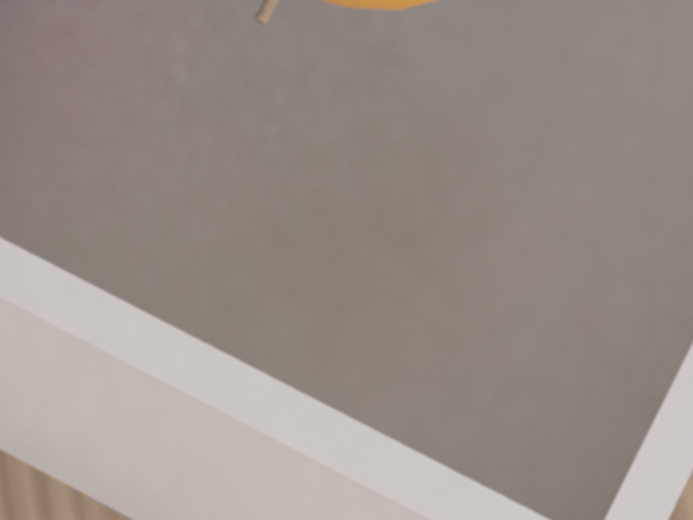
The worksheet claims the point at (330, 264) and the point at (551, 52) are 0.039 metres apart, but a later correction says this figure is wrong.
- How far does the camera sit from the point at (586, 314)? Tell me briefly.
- The point at (586, 314) sits 0.555 metres from the camera.
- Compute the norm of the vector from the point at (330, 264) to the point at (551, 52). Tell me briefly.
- The distance from the point at (330, 264) to the point at (551, 52) is 0.071 metres.
